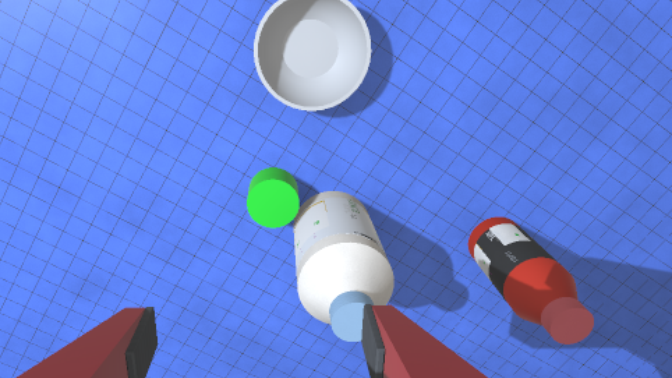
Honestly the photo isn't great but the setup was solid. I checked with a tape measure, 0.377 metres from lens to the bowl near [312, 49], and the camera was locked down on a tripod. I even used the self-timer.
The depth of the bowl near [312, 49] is 0.377 metres.
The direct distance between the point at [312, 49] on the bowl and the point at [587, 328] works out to 0.28 metres.
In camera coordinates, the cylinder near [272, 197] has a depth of 0.389 metres.
